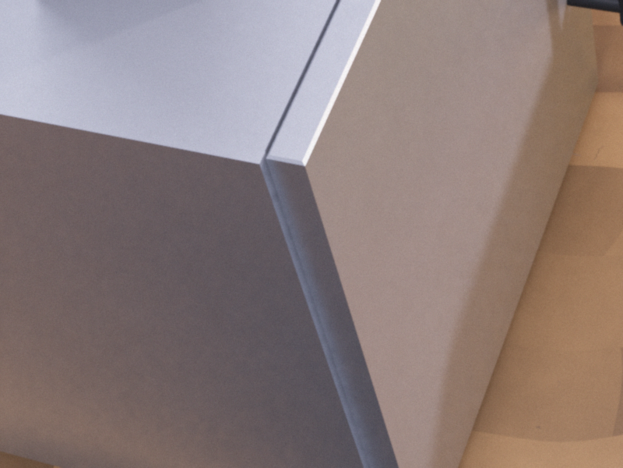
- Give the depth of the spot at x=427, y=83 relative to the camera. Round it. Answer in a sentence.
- It's 0.7 metres away.
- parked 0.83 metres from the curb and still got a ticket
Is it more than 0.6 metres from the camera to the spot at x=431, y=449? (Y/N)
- Y.
